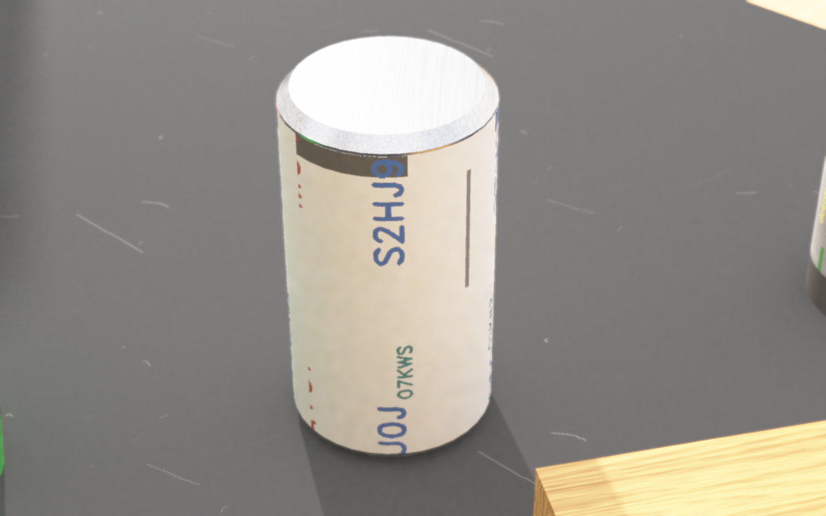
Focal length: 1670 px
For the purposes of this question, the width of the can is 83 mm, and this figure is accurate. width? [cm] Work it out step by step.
Actual size = 8.3 cm (as stated)
There's nothing to calculate: the width is 8.3 cm.
